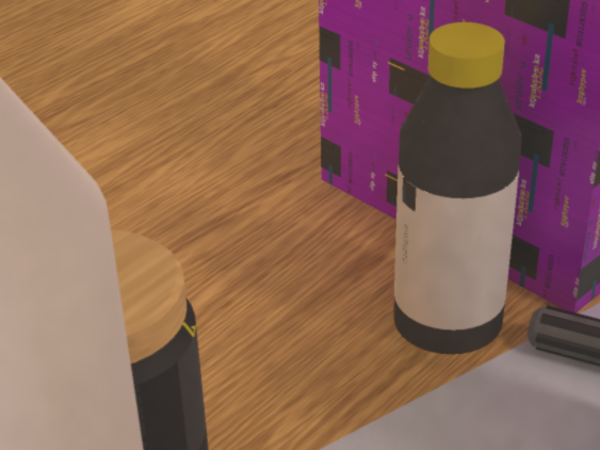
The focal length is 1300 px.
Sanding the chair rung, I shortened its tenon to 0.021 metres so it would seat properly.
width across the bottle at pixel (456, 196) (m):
0.05
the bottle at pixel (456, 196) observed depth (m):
0.538
